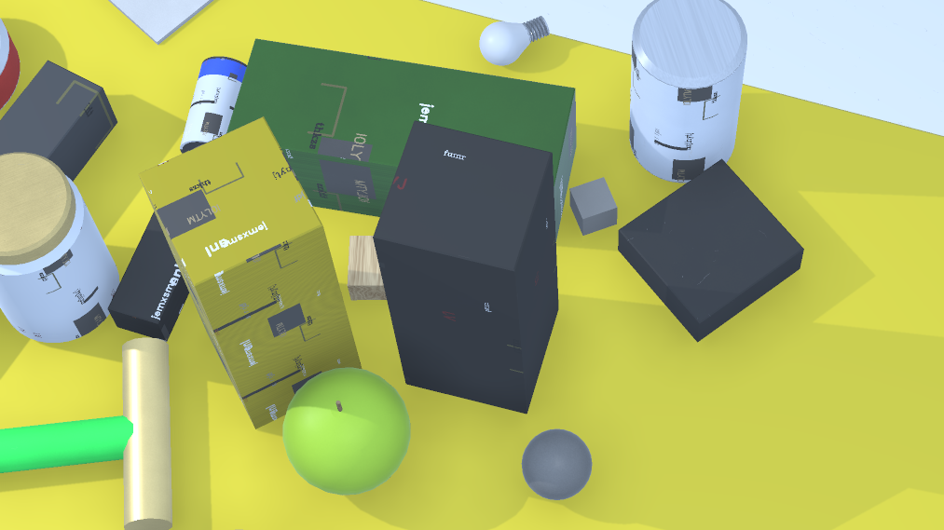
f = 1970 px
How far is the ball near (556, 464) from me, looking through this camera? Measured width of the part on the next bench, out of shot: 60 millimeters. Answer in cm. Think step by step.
Actual span ≈ 3.8 cm
Opposite edges: (532, 489), (580, 440)
Span in the image = √((580 − 532)² + (489 − 440)²) = 69 px
Distance = focal length × actual span ÷ span in the image = 1970 × 3.8 ÷ 69 = 108.5 cm
